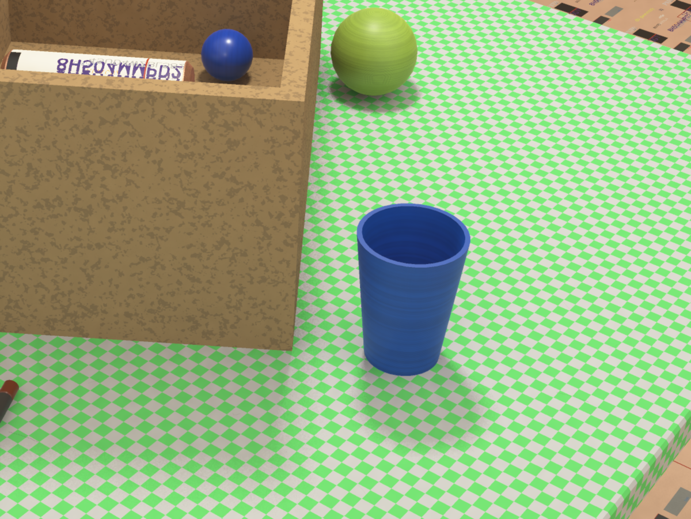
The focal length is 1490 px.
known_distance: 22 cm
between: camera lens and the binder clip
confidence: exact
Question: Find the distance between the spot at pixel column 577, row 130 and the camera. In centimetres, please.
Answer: 113.3cm

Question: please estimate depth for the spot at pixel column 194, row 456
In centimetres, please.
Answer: 81.4cm

